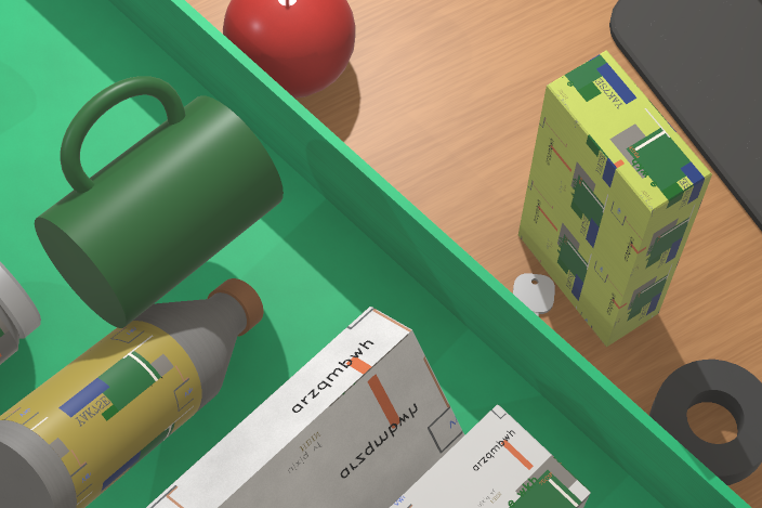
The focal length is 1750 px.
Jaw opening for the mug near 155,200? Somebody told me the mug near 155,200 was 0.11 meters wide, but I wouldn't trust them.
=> about 0.124 meters
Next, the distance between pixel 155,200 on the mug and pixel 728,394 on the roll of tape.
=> about 0.334 meters
